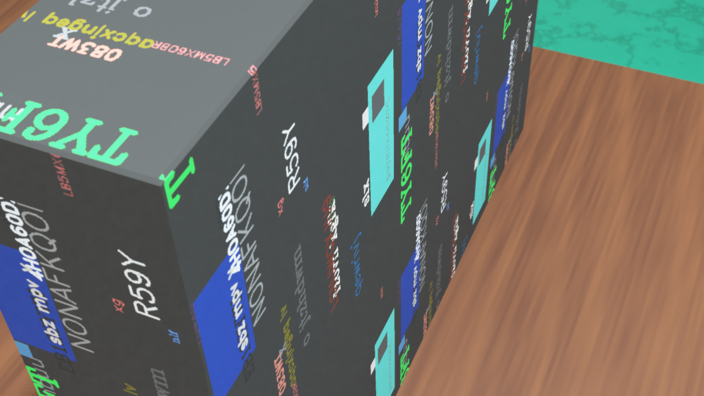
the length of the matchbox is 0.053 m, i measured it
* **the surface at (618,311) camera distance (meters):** 0.413
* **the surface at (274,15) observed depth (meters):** 0.203
